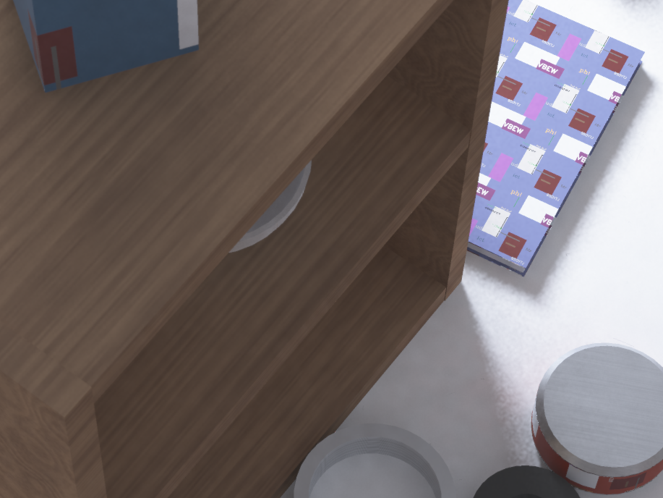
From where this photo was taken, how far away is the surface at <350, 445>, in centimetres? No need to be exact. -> Close to 136 cm.
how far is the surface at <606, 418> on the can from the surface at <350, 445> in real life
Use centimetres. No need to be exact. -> Looks like 15 cm.
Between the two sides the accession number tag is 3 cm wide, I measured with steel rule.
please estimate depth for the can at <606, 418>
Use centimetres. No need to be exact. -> Roughly 136 cm from the viewpoint.
